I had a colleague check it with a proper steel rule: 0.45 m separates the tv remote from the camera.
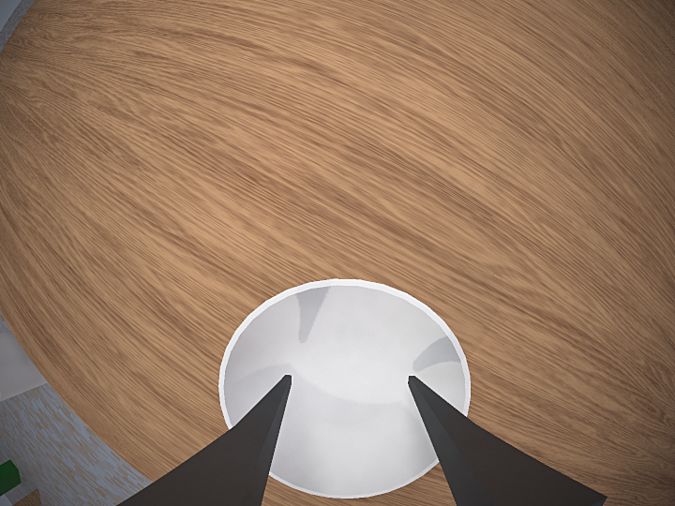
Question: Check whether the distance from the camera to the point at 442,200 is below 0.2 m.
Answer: yes

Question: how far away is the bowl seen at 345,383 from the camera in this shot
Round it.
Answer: 0.17 m

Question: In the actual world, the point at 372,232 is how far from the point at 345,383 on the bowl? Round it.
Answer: 0.09 m

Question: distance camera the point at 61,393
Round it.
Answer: 0.19 m

